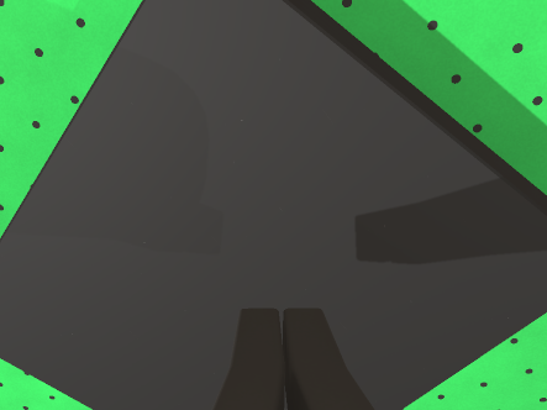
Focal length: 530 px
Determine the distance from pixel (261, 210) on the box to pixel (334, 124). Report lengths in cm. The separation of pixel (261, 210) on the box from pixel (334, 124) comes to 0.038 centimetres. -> 0.038 centimetres can't be right. It looks like about 3.5 centimetres.
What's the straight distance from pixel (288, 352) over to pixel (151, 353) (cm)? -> 9.8 centimetres.
